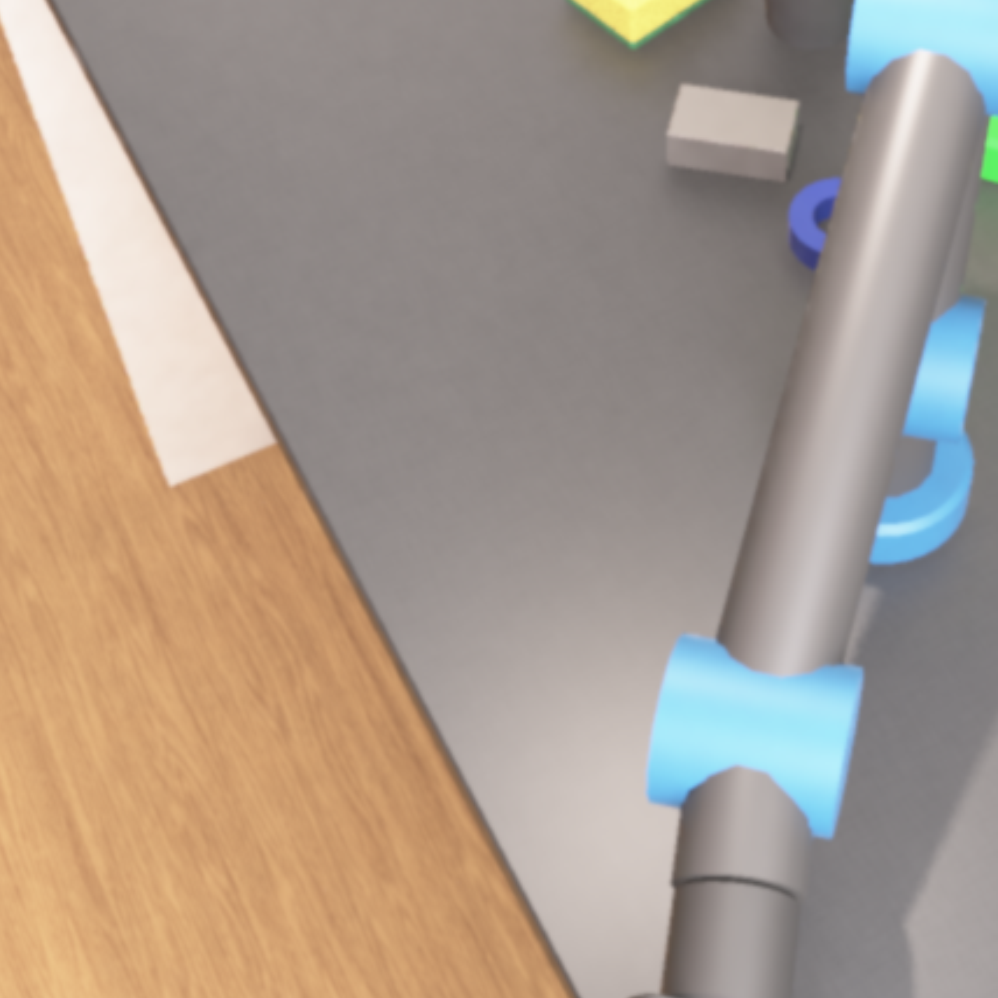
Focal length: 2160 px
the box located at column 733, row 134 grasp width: 0.05 m
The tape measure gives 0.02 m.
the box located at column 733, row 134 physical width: 0.02 m
